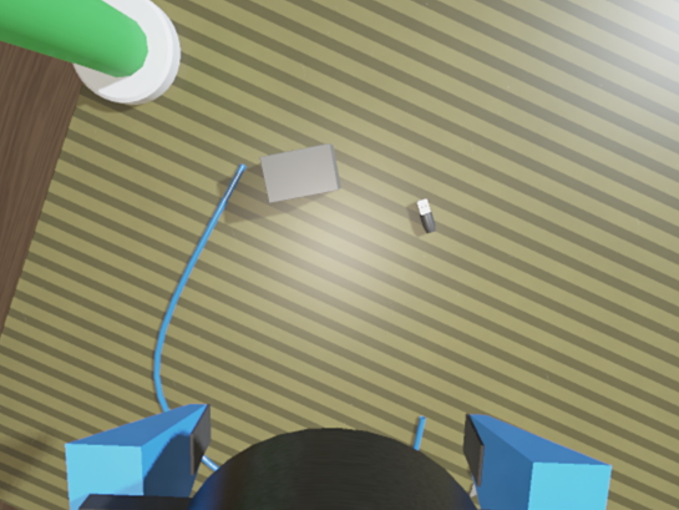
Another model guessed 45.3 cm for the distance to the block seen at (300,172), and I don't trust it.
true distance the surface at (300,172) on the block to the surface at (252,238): 9.4 cm
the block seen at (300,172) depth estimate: 40.7 cm
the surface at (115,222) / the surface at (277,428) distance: 25.2 cm
